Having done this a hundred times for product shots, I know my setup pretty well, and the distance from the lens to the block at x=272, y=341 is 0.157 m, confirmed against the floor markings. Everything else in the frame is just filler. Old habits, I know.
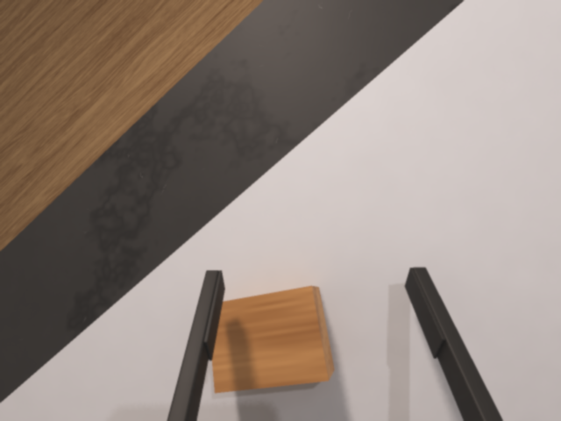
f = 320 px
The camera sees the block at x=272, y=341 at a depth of 0.157 m.
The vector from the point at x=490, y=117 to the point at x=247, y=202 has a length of 0.149 m.
